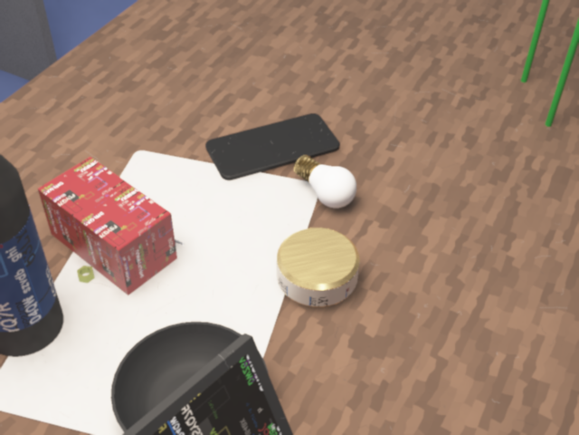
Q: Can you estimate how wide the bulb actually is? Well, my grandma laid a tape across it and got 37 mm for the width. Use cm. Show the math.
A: Actual size = 3.7 cm (from the question)
Answer: 3.7 cm
